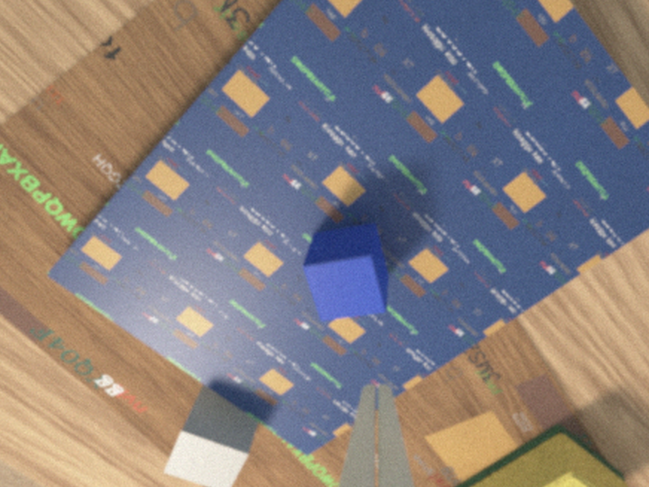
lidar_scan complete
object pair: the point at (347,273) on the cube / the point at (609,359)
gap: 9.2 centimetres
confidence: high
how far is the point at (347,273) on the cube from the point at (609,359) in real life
9.2 centimetres

